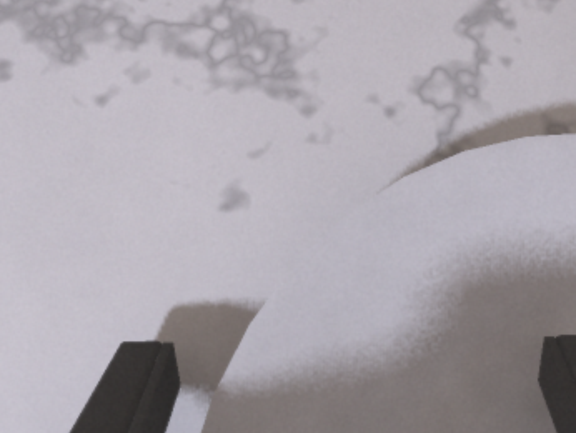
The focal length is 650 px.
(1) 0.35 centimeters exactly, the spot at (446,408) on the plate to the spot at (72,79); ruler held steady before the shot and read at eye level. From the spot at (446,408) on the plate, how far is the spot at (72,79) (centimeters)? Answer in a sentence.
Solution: Roughly 11.7 centimeters. The 0.35 centimeters figure must have the wrong number or unit.
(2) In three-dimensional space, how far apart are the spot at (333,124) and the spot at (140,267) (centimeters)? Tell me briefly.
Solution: Around 5.6 centimeters, point to point.
